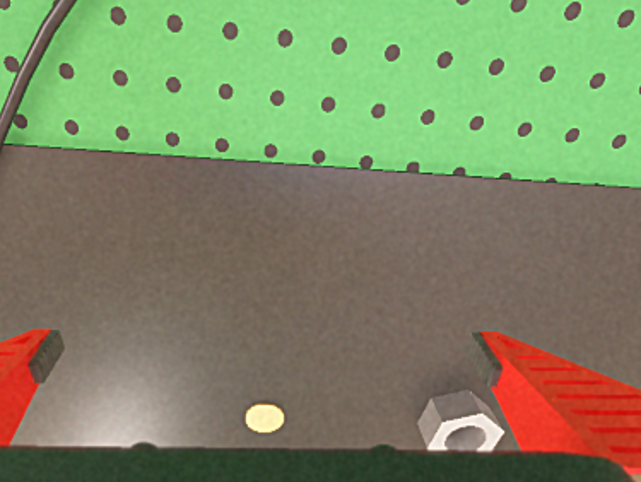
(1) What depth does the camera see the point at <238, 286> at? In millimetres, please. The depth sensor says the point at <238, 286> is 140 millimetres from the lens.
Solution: 140 millimetres.
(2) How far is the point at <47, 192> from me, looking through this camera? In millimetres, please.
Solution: 120 millimetres.
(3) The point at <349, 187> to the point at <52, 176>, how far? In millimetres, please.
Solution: 83 millimetres.
